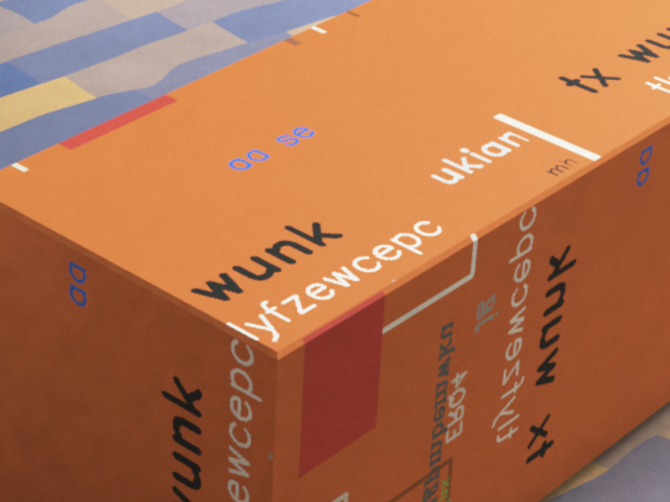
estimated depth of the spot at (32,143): 52.3 cm
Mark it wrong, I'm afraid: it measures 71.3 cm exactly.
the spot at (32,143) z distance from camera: 71.3 cm
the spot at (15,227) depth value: 47.5 cm
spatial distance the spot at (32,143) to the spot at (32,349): 23.4 cm
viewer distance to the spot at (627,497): 56.3 cm
